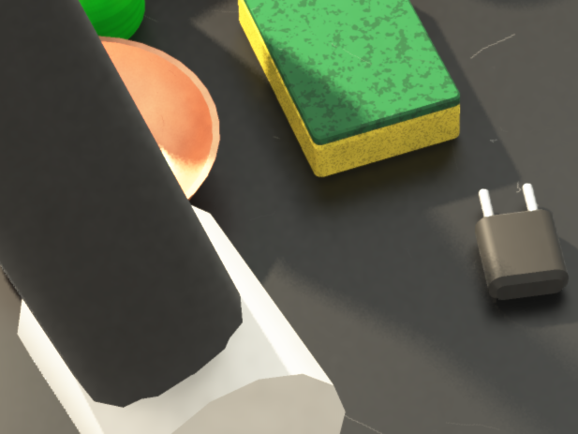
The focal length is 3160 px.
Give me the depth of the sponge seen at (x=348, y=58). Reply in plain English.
Around 54.1 in.
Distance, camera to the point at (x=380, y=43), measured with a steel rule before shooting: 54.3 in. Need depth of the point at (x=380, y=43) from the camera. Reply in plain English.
54.3 in from the camera.
